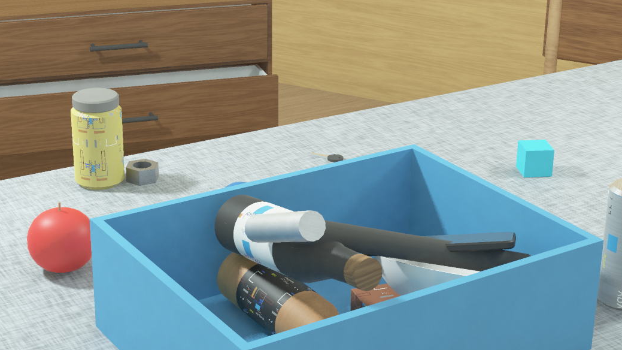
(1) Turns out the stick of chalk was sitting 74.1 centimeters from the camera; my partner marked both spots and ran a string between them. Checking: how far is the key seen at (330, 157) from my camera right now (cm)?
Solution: about 171.9 centimeters
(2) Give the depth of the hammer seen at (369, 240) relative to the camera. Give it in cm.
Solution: about 117.2 centimeters
